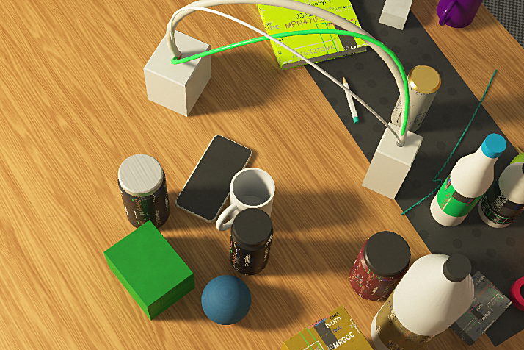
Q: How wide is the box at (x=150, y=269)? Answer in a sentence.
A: For the box at (x=150, y=269), the width is 12.2 centimeters.
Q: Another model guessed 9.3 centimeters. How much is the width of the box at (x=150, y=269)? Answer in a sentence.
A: The physical width of the box at (x=150, y=269) comes out to 12.2 centimeters.
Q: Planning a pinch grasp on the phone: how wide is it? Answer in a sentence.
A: The physical width of the phone comes out to 6.5 centimeters.
